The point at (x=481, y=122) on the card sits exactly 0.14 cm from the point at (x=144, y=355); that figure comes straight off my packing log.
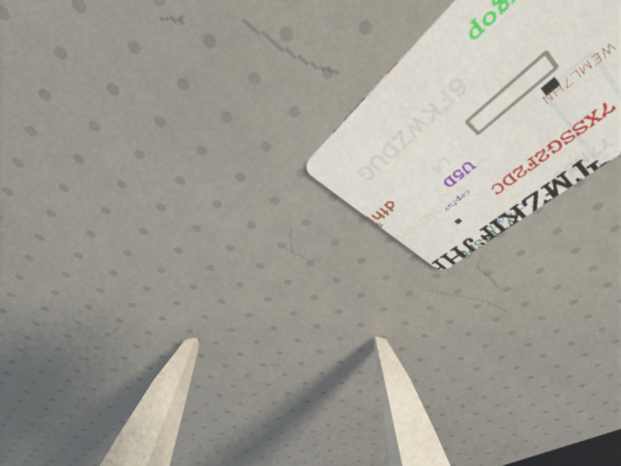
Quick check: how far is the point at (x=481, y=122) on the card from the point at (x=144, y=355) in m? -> It looks closer to 0.138 m, so I'd double-check that 0.14 cm.
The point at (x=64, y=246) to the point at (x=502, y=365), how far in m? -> 0.157 m
